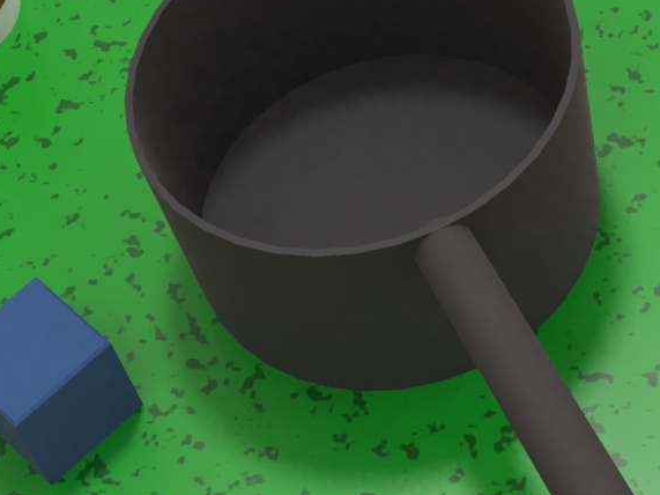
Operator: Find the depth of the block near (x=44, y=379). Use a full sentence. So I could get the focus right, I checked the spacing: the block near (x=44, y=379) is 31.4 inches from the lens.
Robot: The range from the camera to the block near (x=44, y=379) is 31.4 inches.
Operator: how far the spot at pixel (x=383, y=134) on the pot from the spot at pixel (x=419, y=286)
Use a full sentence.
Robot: In the real scene, the spot at pixel (x=383, y=134) on the pot and the spot at pixel (x=419, y=286) are separated by 5.4 inches, point to point.
